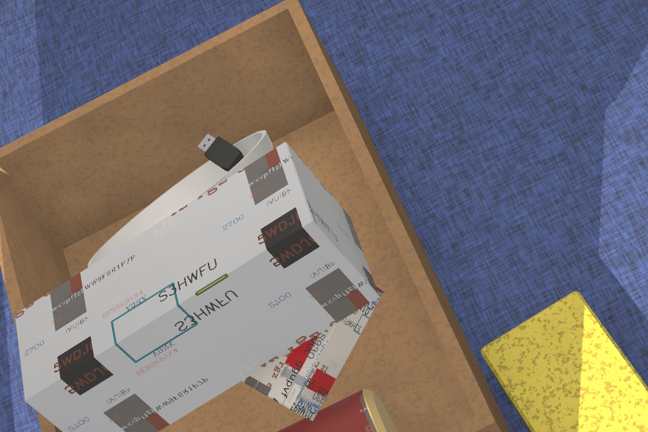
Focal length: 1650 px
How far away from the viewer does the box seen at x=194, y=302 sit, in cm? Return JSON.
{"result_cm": 96.2}
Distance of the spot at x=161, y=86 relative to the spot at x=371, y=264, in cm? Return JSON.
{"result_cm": 19.6}
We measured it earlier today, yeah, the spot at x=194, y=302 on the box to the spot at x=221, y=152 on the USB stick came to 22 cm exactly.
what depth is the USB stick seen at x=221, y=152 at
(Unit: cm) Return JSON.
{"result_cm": 114.1}
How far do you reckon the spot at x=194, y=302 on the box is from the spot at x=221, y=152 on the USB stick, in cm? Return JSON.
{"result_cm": 22}
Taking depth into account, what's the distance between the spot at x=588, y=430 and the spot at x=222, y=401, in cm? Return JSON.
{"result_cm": 26.4}
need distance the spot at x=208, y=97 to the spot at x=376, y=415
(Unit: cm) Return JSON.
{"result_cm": 29.9}
